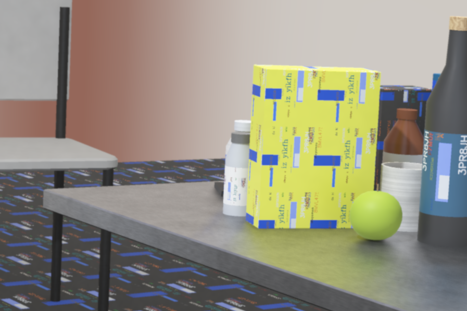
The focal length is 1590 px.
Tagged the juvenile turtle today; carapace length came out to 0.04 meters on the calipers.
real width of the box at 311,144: 0.17 meters
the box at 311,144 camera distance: 2.15 meters
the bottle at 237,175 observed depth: 2.23 meters
